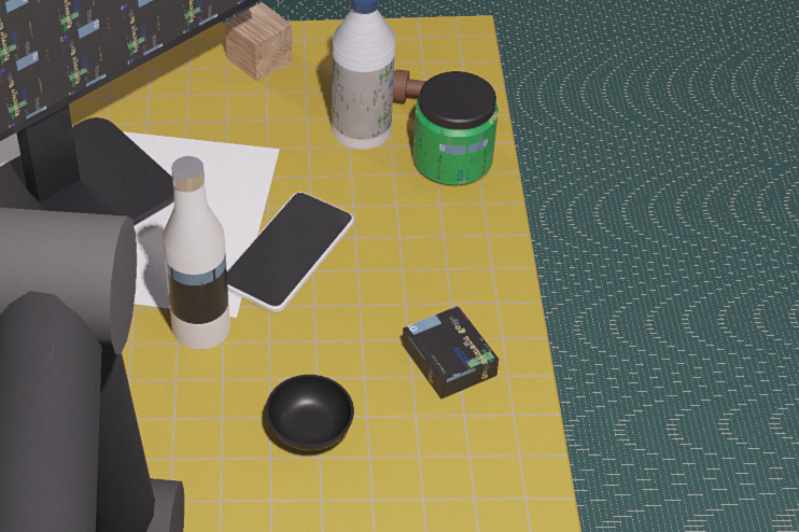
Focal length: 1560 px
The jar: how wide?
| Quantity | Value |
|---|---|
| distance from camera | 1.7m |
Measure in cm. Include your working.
Distance ≈ 170.0 cm (as stated)
Edges: (415, 125), (496, 130)
Size in the image = √((496 - 415)² + (130 - 125)²) = 81 px
True size = distance · size in the image / focal length = 170.0 · 81 / 1560 = 8.8 cm
